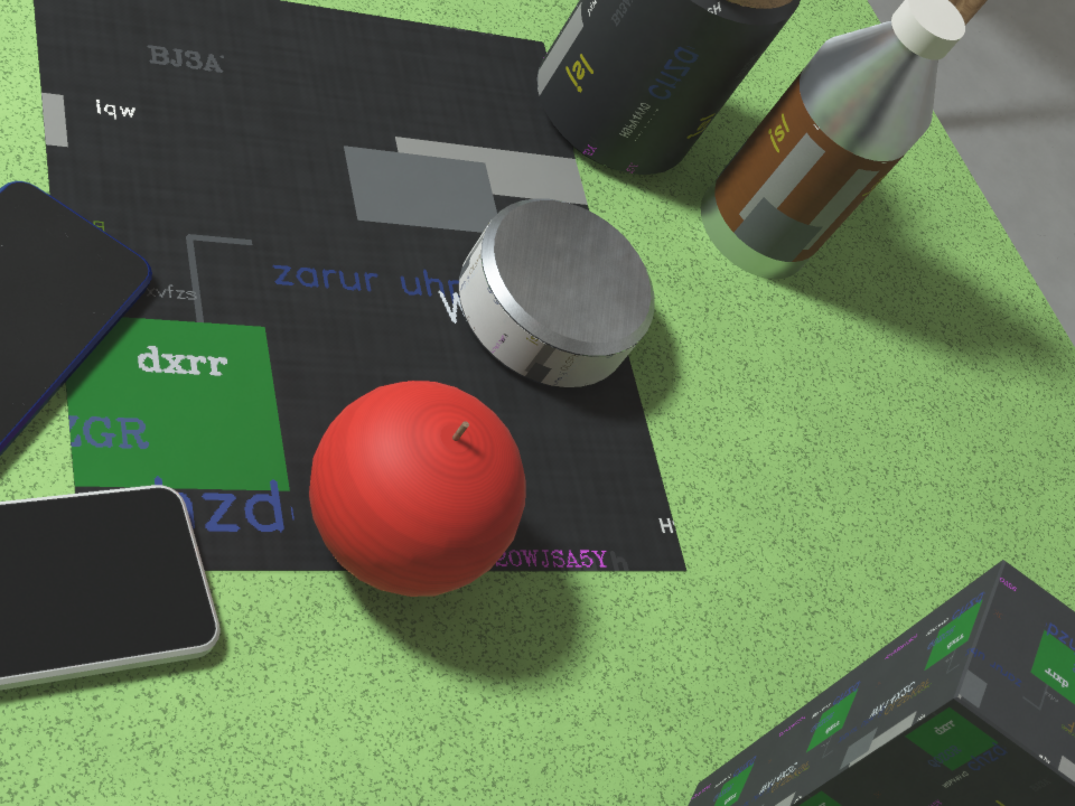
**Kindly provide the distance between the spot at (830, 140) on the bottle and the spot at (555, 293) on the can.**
approximately 15.2 centimetres

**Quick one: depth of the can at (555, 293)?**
approximately 75.1 centimetres

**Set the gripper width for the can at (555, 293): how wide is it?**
approximately 8.3 centimetres

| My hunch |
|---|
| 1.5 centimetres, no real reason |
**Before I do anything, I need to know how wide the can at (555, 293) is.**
approximately 8.3 centimetres

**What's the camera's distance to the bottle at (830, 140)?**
approximately 79.3 centimetres

